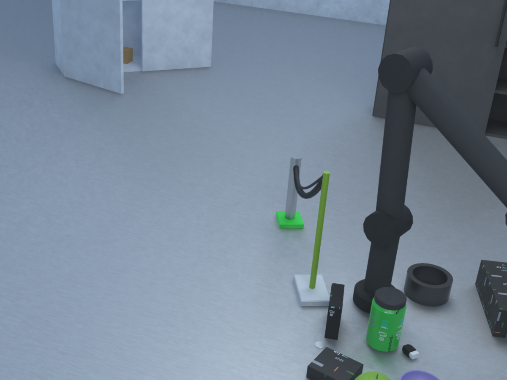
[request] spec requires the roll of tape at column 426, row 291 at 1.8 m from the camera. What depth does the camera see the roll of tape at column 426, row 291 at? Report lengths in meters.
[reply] approx. 1.5 m
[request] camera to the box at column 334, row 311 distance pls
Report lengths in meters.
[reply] approx. 1.3 m
